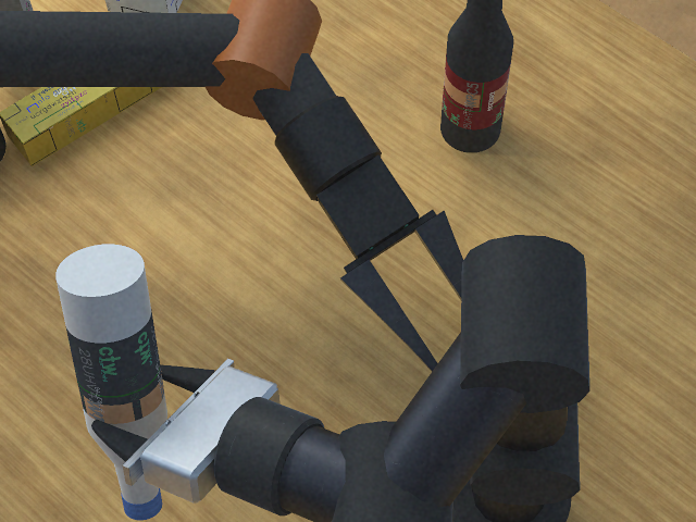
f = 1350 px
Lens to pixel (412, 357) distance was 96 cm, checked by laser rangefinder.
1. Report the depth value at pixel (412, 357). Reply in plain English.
According to the information above, 96 cm.
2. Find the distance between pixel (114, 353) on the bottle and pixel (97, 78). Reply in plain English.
It comes to 21 cm.
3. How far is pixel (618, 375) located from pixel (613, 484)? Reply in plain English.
I get 8 cm.
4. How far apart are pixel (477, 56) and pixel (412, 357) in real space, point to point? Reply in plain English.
Straight line: 22 cm.
